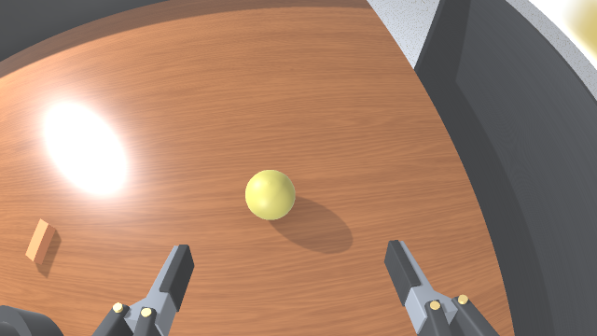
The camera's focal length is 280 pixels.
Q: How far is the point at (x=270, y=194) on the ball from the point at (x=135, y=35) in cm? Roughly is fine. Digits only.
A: 43
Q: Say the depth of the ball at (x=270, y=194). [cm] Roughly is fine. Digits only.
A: 21
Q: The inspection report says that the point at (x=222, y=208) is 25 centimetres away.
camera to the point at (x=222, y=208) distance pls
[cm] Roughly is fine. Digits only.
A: 25
